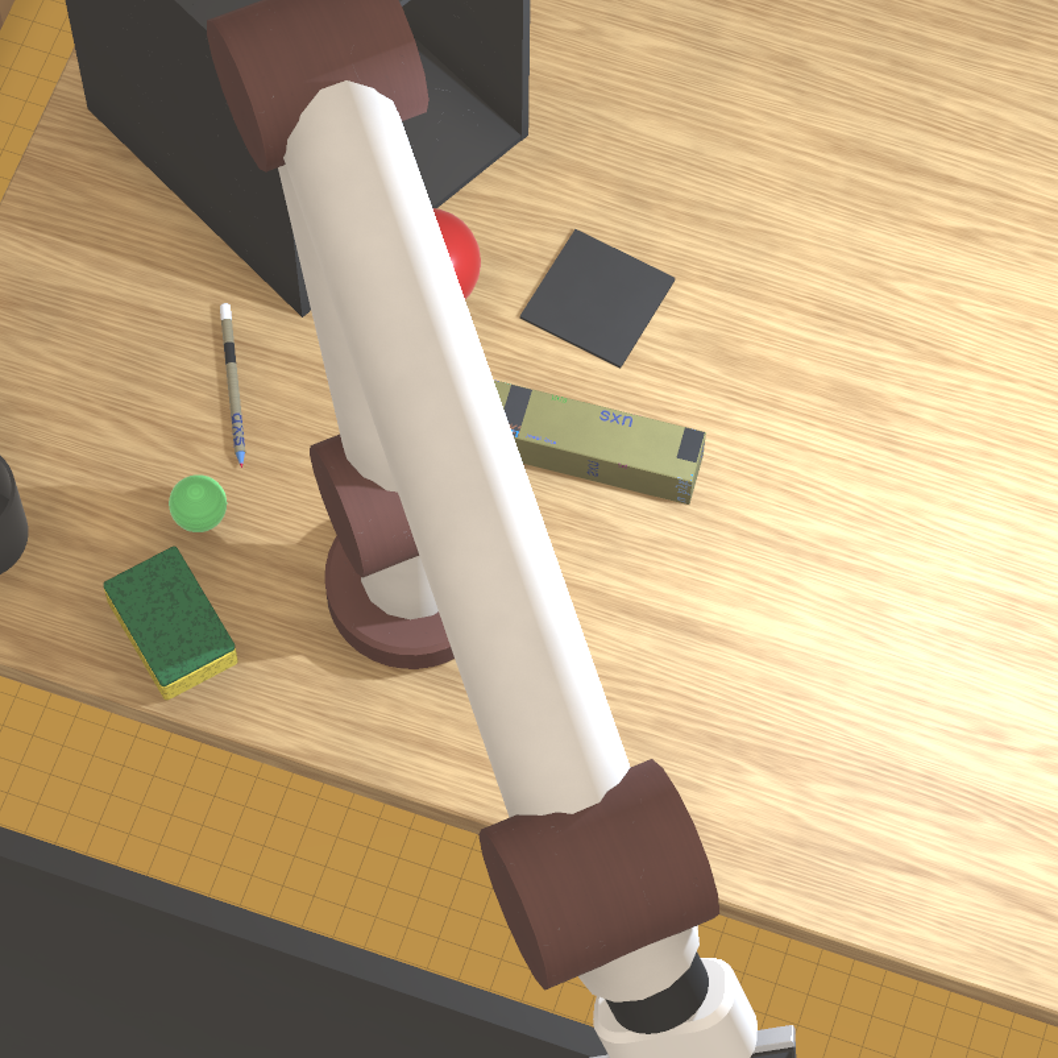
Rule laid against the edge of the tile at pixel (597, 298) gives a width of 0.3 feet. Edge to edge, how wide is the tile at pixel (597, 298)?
0.3 feet
